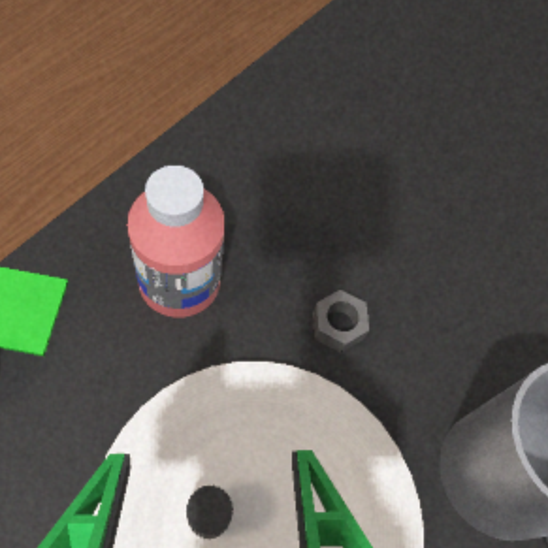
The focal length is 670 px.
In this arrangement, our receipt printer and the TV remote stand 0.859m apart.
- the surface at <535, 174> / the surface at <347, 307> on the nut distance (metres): 0.192
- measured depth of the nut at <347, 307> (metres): 0.439
